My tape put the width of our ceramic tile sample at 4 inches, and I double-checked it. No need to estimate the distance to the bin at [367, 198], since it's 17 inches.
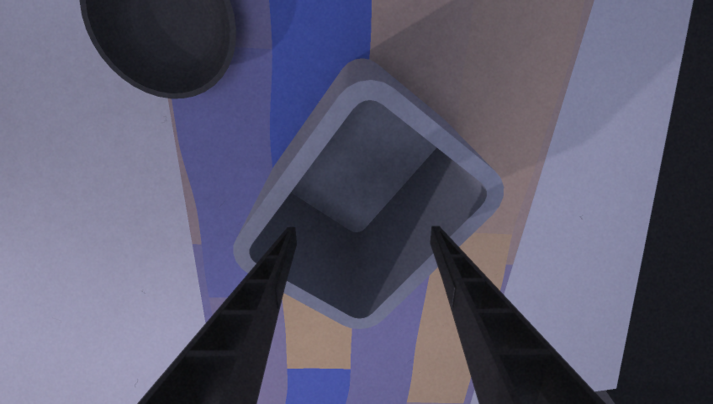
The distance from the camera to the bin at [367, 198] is 17 inches.
